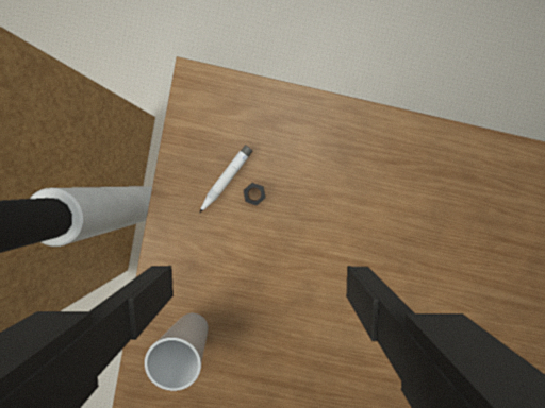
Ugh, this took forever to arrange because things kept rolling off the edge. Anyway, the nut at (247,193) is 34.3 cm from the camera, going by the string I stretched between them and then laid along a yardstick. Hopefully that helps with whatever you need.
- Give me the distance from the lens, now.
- 34.3 cm
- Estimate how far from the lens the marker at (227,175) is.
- about 34.2 cm
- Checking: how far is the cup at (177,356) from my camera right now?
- about 34.4 cm
